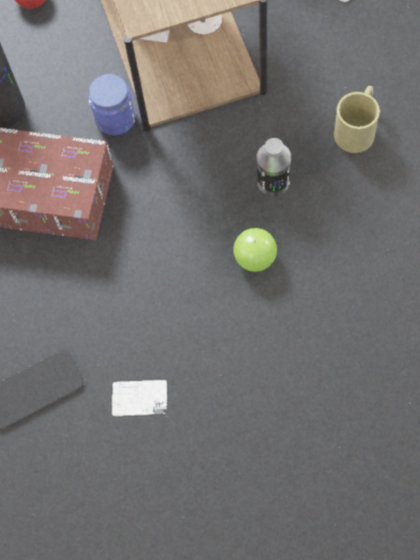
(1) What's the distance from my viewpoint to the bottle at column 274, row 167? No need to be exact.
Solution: 1.7 m
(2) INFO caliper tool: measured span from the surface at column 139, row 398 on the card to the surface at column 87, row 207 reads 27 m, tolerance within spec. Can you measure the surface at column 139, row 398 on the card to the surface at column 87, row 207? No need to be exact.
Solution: 27 m can't be right. It looks like about 0.3 m.
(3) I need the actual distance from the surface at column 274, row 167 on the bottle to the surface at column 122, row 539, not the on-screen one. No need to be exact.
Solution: 0.6 m
